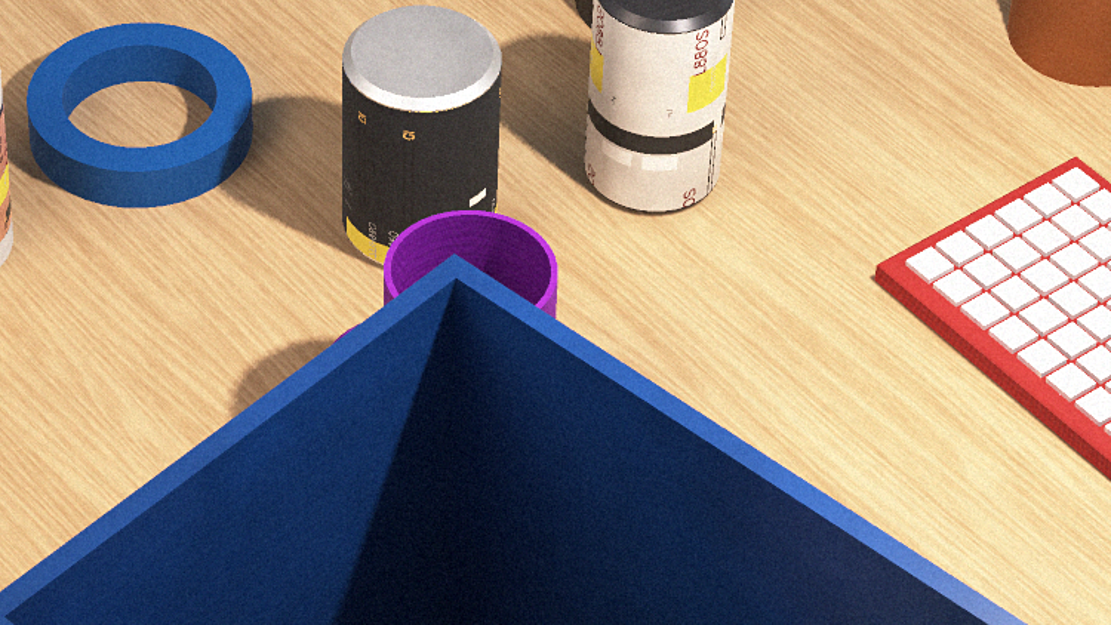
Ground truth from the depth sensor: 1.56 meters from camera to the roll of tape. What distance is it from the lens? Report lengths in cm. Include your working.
Distance from the camera ≈ 156.0 cm (your figure)
No estimate is needed, so the answer is 156.0 cm.
